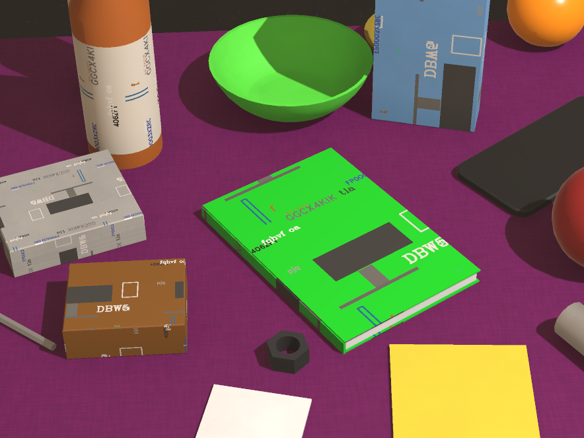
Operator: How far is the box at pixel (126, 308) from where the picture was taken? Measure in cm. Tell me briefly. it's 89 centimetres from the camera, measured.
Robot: The box at pixel (126, 308) sits 89 centimeters from the camera.
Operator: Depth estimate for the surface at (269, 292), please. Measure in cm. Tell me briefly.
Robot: Relative to the camera, the surface at (269, 292) sits at a depth of 94 centimeters.
